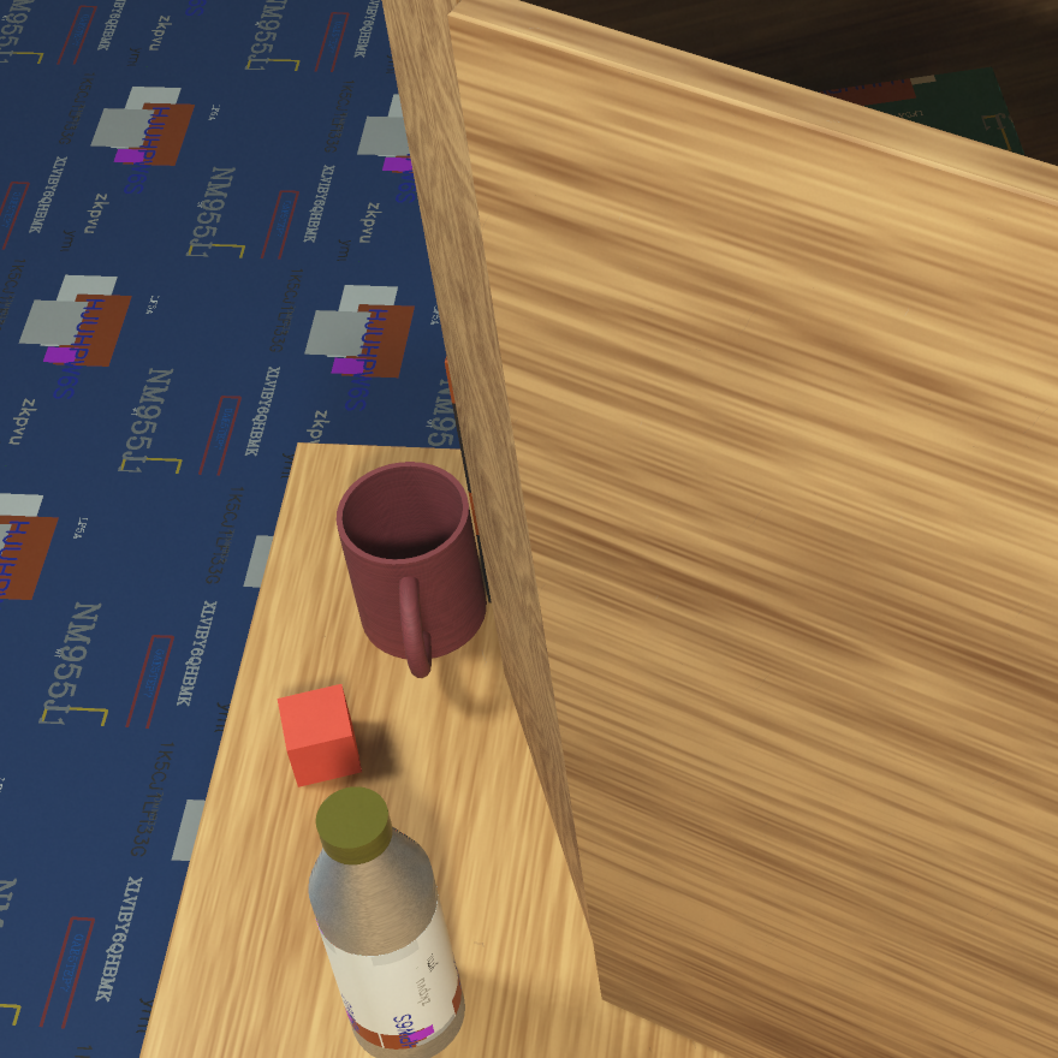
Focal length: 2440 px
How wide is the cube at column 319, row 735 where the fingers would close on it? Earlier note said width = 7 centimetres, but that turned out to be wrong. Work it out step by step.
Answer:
Depth ≈ 119.9 cm
Edge pixels: (285, 743), (352, 727)
Apparent span = √((352 − 285)² + (743 − 727)²) = 69 px
True span = depth × apparent span / focal length = 119.9 × 69 / 2440 = 3.4 cm
